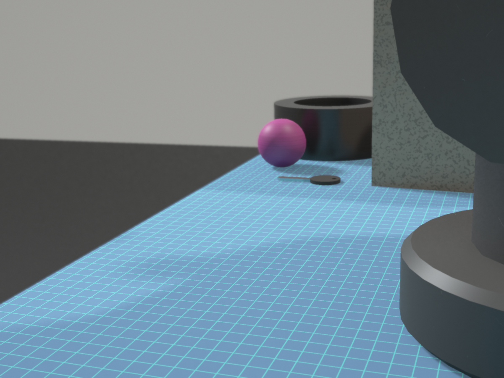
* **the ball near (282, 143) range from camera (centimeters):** 59.5
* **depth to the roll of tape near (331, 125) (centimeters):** 63.2
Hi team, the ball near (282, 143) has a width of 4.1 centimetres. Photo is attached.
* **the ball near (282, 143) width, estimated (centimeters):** 4.1
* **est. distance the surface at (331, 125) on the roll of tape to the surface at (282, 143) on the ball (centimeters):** 6.1
